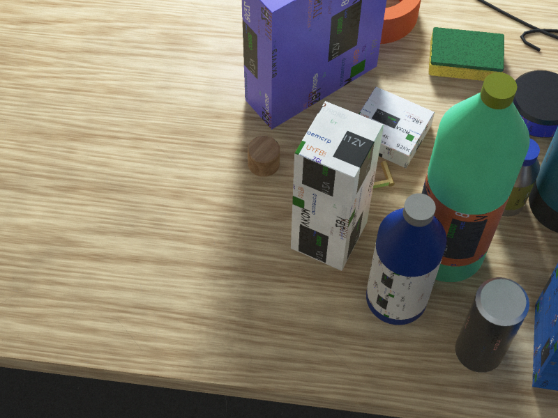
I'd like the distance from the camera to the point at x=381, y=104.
around 48.5 inches
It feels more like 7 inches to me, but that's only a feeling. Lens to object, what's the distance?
around 48.5 inches
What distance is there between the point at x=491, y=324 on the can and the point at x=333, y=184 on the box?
around 8.2 inches
